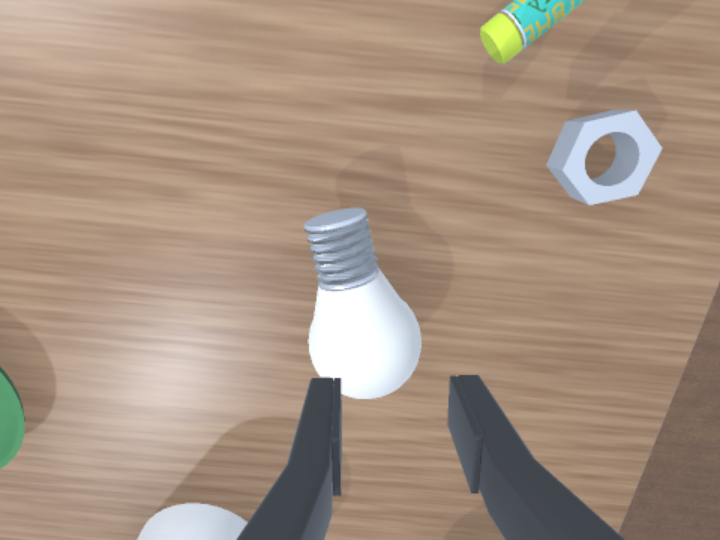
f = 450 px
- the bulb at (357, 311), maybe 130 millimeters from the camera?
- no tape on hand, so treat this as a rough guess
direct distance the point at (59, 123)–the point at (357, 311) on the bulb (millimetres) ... 148
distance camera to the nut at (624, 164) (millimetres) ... 182
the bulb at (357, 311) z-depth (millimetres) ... 170
